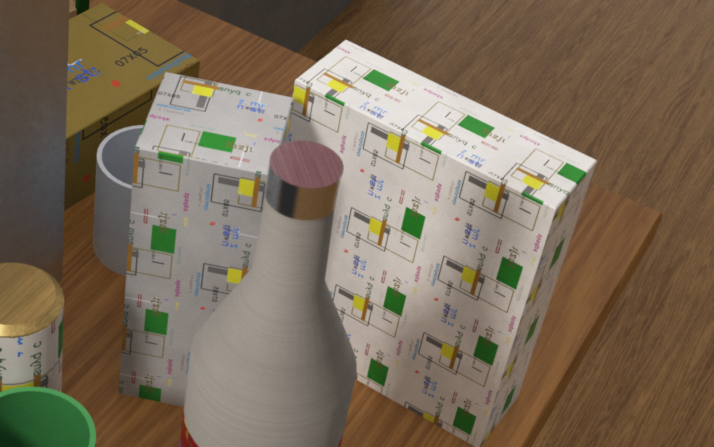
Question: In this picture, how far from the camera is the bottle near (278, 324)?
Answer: 61.2 cm

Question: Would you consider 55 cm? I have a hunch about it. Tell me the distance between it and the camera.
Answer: 61.2 cm

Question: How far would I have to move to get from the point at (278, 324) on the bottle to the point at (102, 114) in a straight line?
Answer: 39.4 cm

